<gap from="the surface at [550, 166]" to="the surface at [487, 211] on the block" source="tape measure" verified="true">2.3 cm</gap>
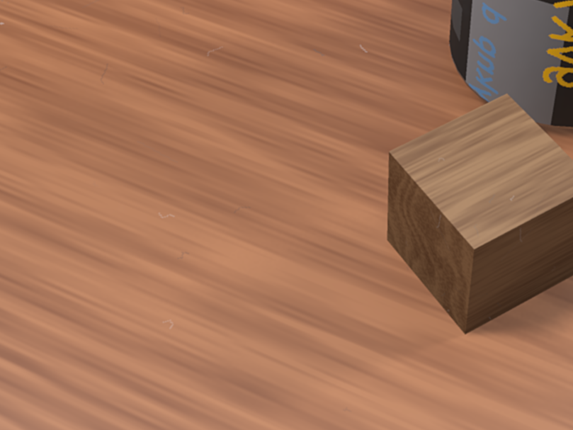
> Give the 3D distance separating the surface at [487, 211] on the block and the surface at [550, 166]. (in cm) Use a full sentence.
Between the surface at [487, 211] on the block and the surface at [550, 166], the distance is 2.3 cm.
